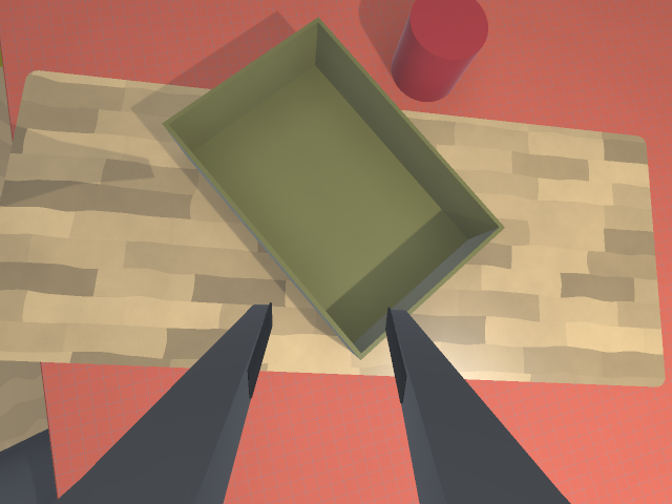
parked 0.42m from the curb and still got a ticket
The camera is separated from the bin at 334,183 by 0.3m.
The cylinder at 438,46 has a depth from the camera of 0.26m.
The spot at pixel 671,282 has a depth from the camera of 0.32m.
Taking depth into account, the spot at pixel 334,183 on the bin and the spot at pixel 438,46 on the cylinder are 0.12m apart.
